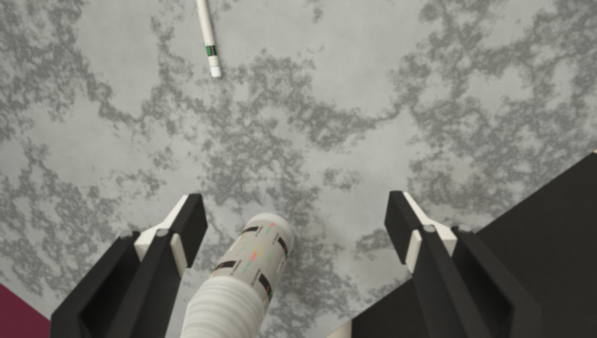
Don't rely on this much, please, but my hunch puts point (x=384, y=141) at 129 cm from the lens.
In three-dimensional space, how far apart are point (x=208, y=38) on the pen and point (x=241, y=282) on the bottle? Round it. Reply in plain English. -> Somewhere around 19 cm.
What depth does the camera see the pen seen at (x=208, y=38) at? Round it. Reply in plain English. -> Around 23 cm.
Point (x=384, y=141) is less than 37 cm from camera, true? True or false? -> true
